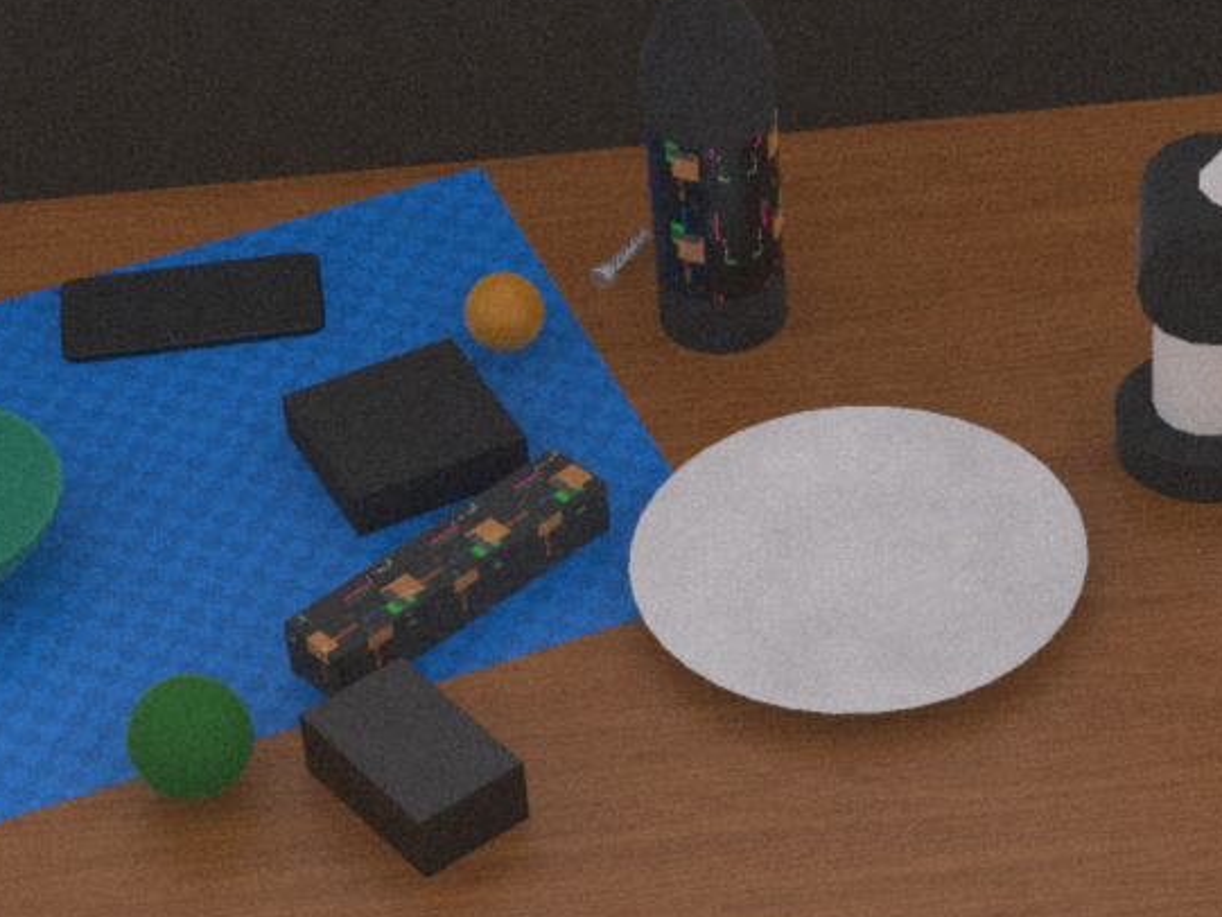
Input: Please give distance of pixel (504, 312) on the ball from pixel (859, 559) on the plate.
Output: Around 0.28m
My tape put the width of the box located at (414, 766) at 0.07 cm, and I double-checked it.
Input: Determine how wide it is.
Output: 0.07 cm can't be right. It looks like about 0.07m.
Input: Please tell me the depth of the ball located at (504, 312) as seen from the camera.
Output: Around 2.59m
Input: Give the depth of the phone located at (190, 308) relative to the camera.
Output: Around 2.65m
